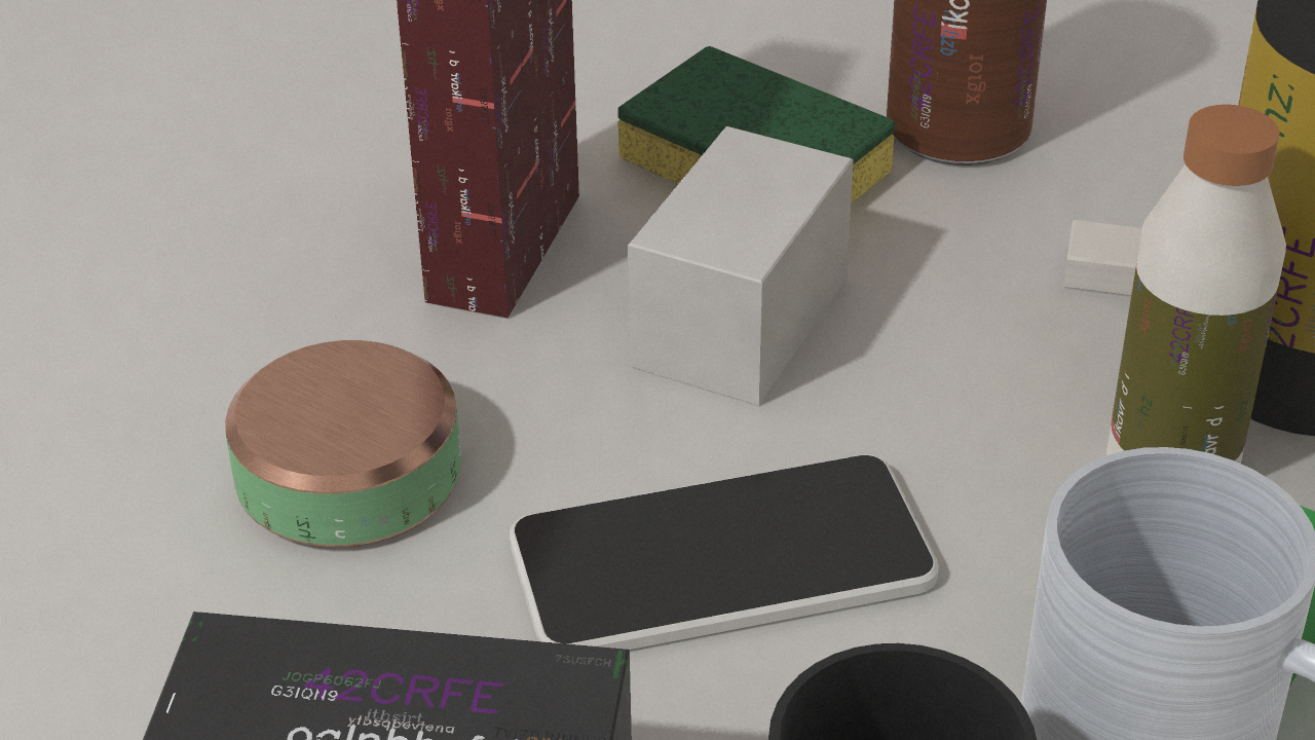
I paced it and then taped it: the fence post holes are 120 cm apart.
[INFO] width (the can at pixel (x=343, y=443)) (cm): 8.2
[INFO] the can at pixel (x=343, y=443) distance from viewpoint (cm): 81
